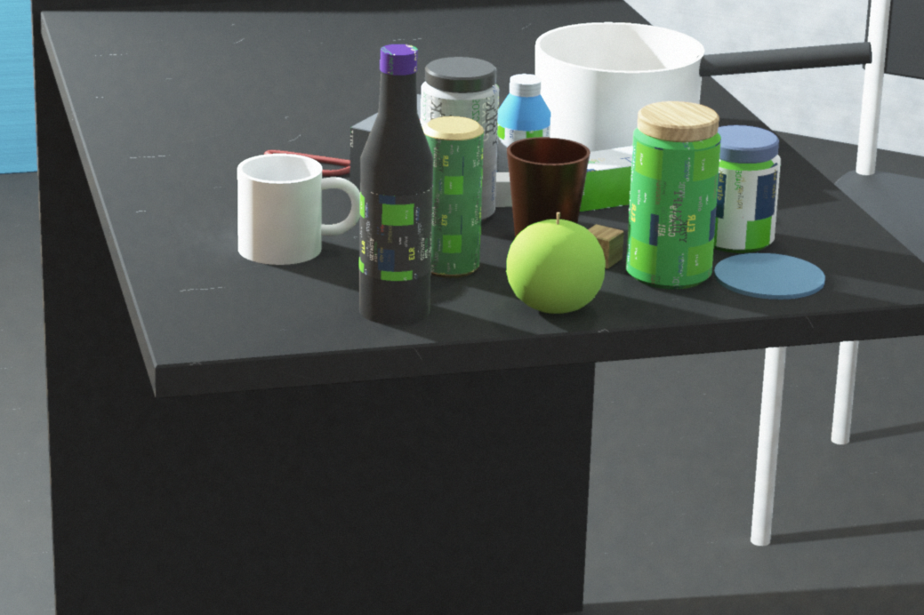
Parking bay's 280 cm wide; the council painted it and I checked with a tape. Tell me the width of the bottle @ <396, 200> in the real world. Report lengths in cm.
roughly 6 cm
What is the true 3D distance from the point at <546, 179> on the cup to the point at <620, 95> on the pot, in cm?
roughly 27 cm
